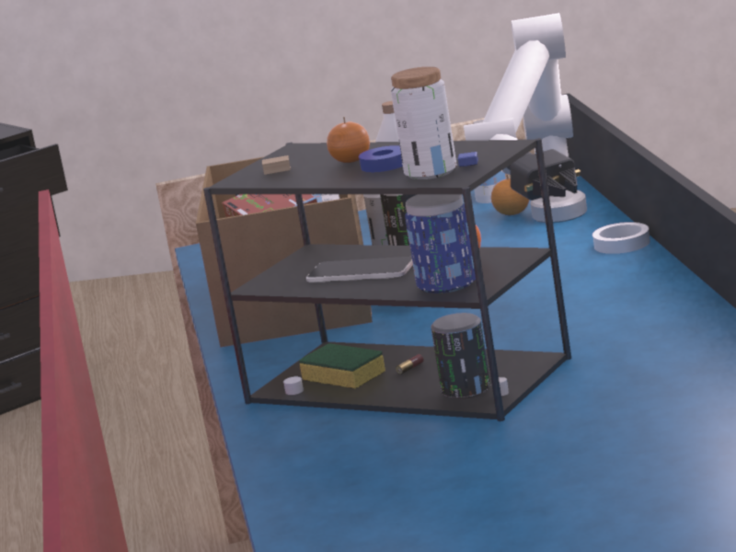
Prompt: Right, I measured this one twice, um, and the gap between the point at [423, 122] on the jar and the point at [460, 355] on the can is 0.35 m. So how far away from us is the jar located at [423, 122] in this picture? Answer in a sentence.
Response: The jar located at [423, 122] sits 2.68 m from the camera.

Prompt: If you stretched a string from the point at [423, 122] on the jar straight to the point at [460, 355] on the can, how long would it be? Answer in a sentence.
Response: As the crow flies, the point at [423, 122] on the jar to the point at [460, 355] on the can is 0.35 m.

